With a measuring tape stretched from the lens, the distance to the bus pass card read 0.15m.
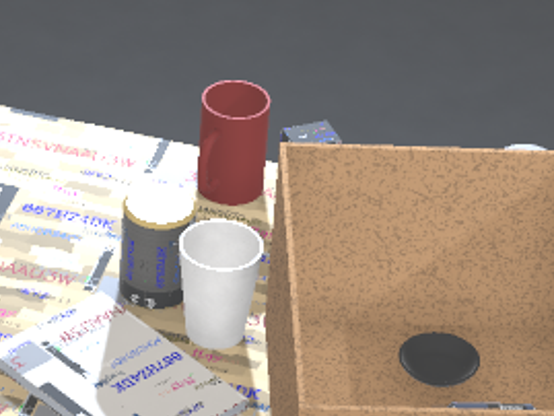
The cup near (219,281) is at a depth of 3.2m.
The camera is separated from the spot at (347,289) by 3.3m.
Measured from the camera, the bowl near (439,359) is 3.2m away.
